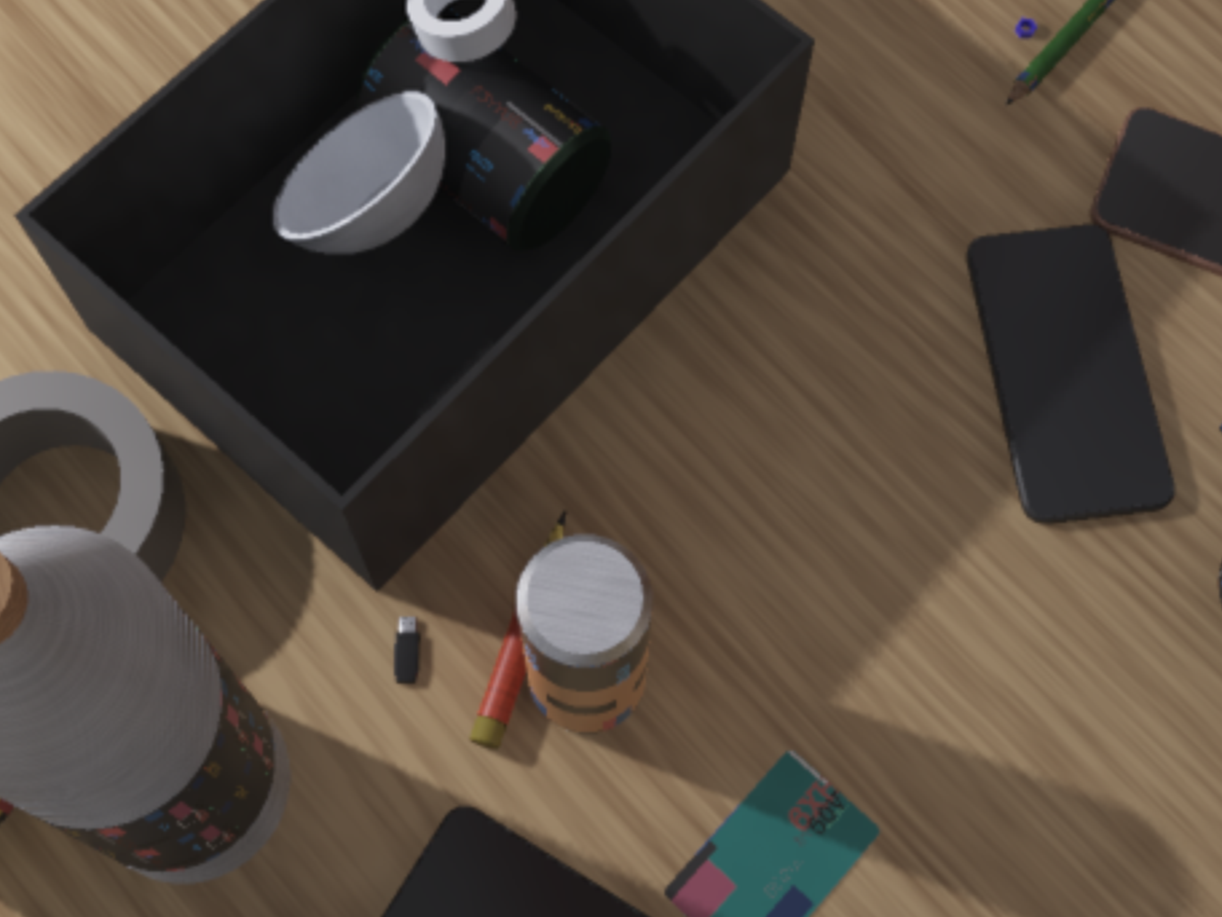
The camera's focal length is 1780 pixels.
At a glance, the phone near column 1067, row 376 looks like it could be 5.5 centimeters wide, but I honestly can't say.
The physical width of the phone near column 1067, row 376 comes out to 7.4 centimeters.
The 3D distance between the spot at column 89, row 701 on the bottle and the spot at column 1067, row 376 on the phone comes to 50.3 centimeters.
